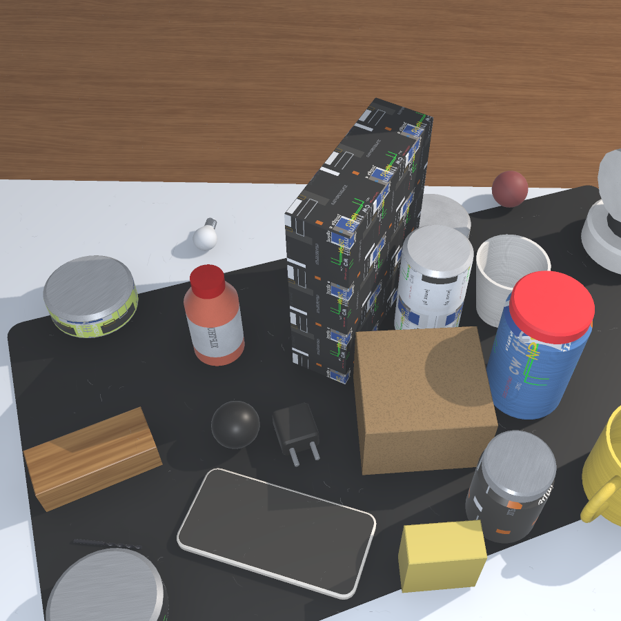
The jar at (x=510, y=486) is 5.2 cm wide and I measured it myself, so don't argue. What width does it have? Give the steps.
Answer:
Physical size = 5.2 cm, as given
There's nothing to calculate: the width is 5.2 cm.
